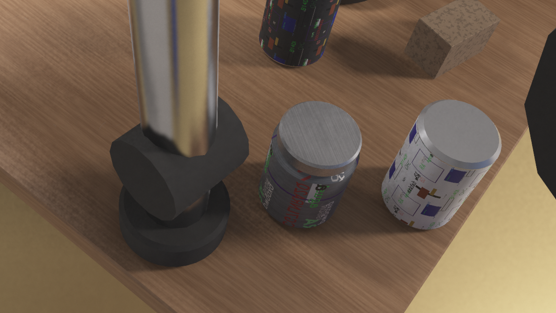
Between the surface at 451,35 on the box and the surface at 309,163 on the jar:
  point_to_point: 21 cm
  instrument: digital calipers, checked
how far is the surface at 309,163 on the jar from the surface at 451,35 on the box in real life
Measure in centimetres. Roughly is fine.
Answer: The segment joining the surface at 451,35 on the box and the surface at 309,163 on the jar has a length of 21 cm.
